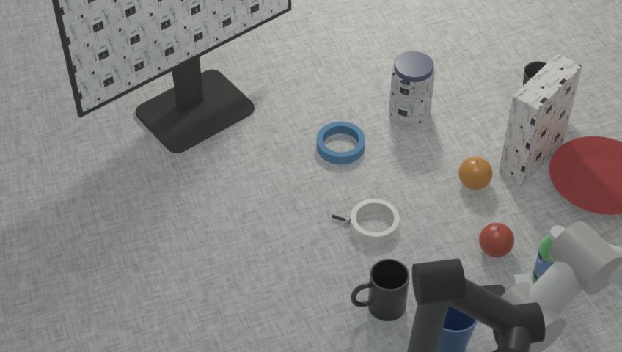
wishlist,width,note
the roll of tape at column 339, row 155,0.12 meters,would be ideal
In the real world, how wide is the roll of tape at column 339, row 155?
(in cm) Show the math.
Depth ≈ 235.0 cm
Endpoints: (317, 143), (364, 143)
Apparent size = 364 - 317 = 47 px
Focal length ≈ 1130 px
True size = depth * apparent size / focal length = 235.0 * 47 / 1130 = 9.8 cm
